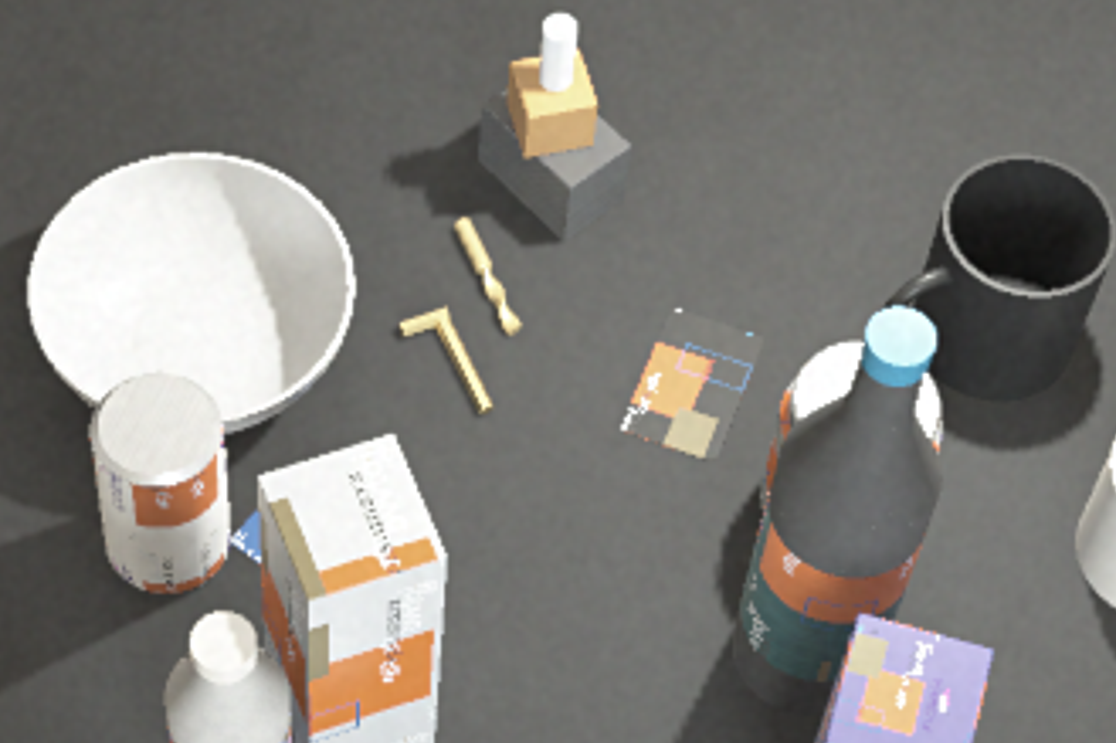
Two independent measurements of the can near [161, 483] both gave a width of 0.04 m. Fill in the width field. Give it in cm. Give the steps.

True size ~ 4.0 cm (given)
So the width is 4.0 cm.
